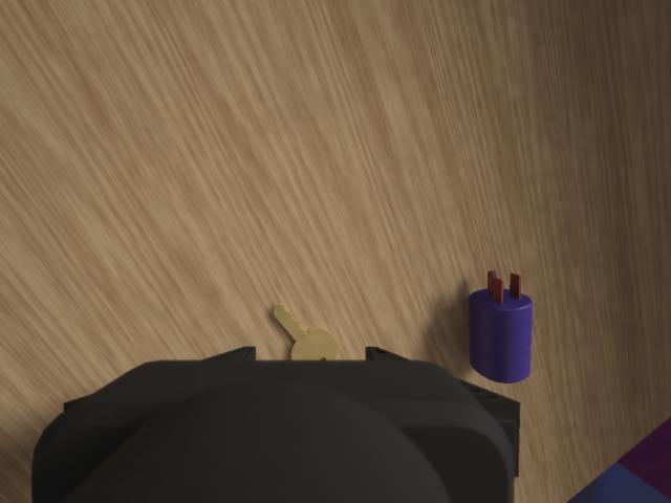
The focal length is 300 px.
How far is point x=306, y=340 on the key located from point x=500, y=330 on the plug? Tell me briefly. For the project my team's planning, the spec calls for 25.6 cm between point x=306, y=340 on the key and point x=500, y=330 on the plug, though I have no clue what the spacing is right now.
That's roughly 10.9 cm.
